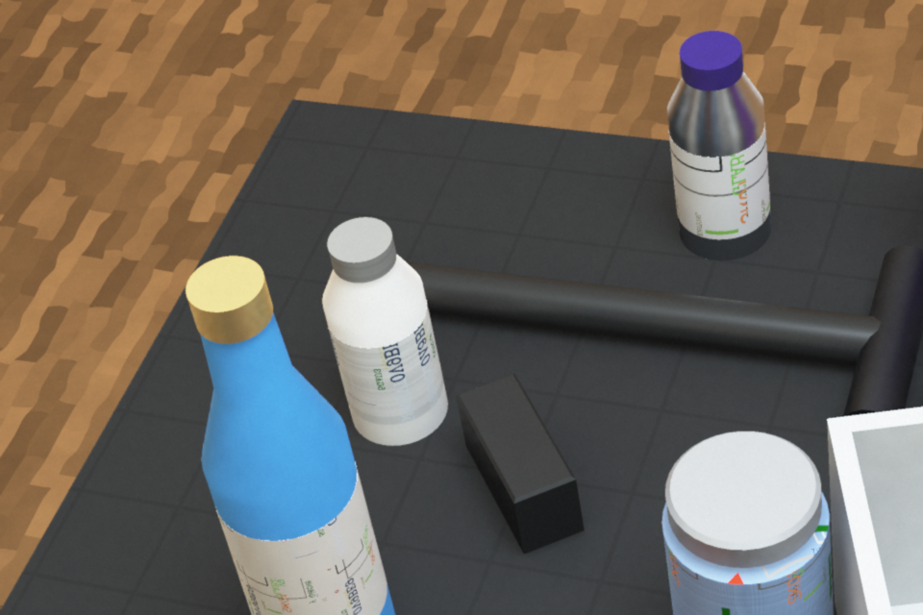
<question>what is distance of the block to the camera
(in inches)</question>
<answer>Depth: 40 inches.</answer>
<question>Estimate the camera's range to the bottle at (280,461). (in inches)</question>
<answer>Around 34.6 inches.</answer>
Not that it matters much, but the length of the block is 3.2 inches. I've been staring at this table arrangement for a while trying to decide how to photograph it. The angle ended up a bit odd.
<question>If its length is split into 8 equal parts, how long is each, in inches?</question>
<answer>That would be 0.4 inches.</answer>
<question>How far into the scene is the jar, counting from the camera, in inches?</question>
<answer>33.8 inches.</answer>
